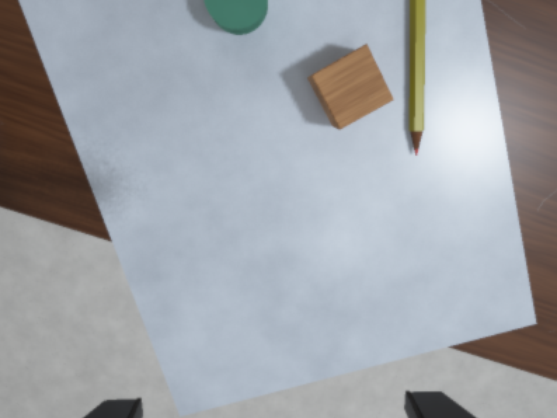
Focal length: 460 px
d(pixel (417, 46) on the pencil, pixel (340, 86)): 6.8 cm.
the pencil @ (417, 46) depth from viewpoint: 31 cm.
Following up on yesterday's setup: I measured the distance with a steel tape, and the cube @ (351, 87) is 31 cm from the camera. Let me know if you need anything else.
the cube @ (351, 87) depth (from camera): 31 cm.
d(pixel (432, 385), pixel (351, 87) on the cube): 148.6 cm.
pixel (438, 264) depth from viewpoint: 38.4 cm.
